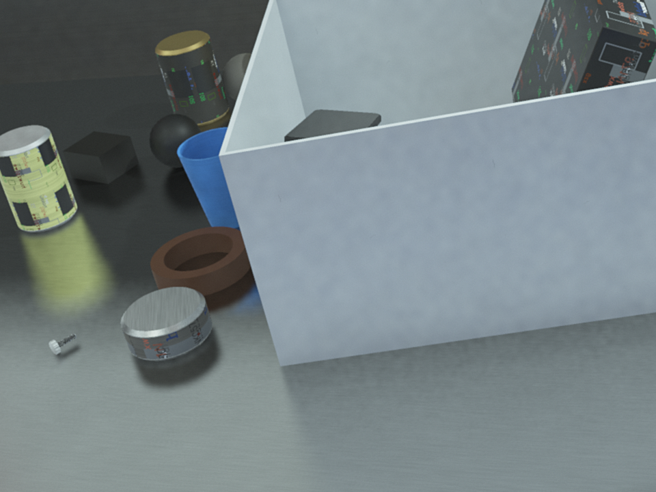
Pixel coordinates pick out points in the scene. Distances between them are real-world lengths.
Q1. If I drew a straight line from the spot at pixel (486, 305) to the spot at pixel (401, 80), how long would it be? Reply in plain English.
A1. ~40.7 cm

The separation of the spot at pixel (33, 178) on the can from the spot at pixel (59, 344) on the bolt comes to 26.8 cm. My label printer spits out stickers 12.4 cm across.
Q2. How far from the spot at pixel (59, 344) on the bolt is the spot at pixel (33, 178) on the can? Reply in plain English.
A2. You said it's 26.8 cm.

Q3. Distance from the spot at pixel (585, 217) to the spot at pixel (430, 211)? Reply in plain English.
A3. Straight line: 12.1 cm.

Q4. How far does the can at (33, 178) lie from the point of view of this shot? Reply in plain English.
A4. Depth: 141.3 cm.

